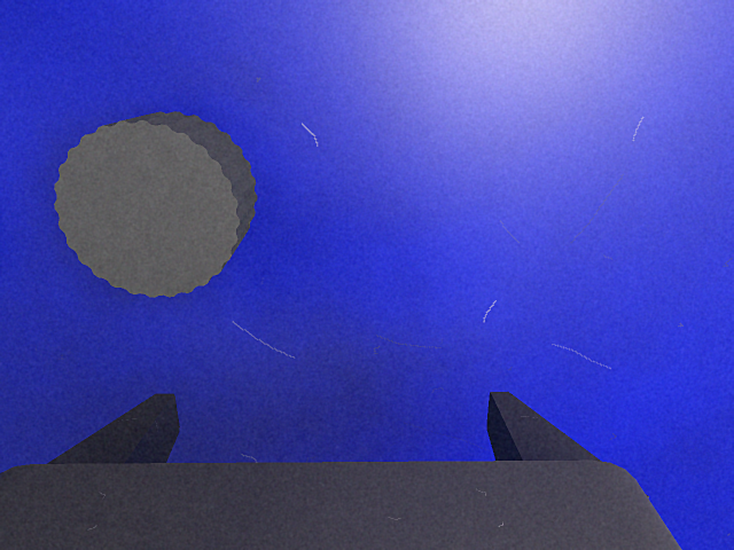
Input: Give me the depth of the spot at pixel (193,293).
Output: Approximately 204 millimetres
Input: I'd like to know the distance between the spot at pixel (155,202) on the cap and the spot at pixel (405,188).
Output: Approximately 83 millimetres
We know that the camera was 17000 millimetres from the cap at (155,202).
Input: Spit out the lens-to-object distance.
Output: About 159 millimetres, going by the photo. Is 17000 millimetres a typo?
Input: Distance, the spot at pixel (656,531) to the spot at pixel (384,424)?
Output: Approximately 146 millimetres
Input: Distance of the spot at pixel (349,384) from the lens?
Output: Approximately 220 millimetres
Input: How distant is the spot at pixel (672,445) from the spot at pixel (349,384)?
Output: Approximately 143 millimetres
